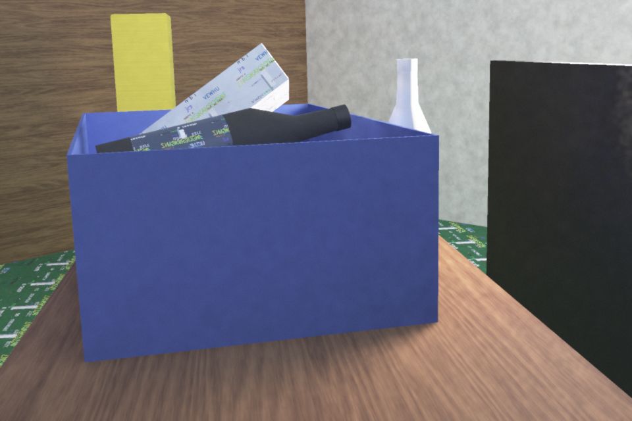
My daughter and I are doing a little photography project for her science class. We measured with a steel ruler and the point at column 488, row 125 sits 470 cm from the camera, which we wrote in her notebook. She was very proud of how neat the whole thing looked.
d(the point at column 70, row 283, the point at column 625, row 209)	87.3 cm.
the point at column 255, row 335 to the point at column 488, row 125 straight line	390.4 cm.
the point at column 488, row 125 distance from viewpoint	470 cm.
